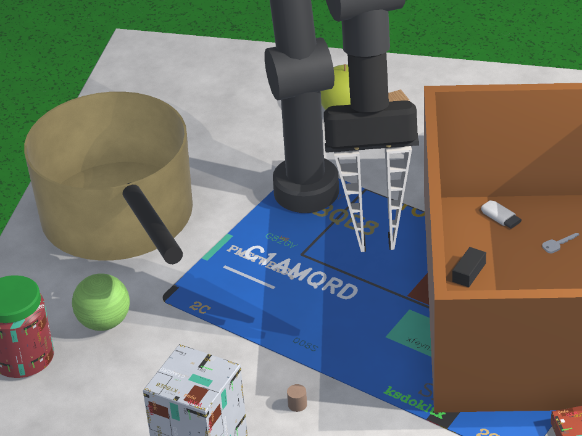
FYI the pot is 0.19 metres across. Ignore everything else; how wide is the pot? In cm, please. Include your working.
True size ≈ 19.0 cm (given)
No estimate is needed, so the answer is 19.0 cm.
